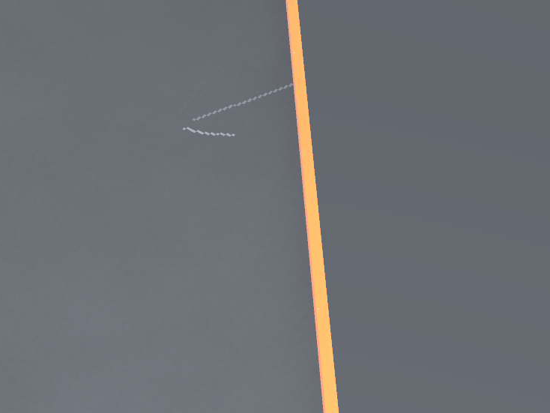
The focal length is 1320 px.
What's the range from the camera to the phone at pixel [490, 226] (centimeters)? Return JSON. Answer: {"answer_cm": 24}
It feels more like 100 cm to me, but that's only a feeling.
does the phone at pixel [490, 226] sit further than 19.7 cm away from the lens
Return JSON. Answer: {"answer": true}
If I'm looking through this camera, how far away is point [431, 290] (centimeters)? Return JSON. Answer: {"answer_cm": 23.1}
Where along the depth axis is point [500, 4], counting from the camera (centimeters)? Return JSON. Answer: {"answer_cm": 28.1}
